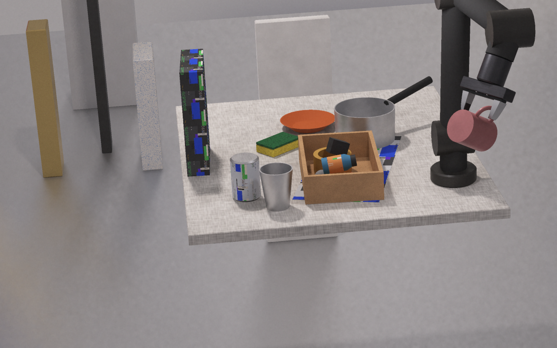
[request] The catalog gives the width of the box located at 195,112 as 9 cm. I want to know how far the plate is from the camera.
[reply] ~579 cm.
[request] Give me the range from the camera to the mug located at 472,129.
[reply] ~458 cm.
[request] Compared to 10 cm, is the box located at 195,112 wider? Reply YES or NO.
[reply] NO.
